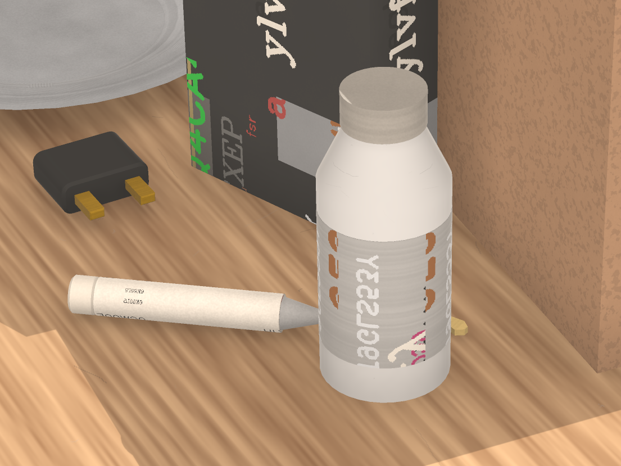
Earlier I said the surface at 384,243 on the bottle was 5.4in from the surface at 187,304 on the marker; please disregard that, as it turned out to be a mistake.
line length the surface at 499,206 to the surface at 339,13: 3.8in.
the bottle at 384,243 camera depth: 35in.
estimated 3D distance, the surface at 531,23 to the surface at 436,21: 2.8in.
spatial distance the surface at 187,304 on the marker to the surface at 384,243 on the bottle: 4in.
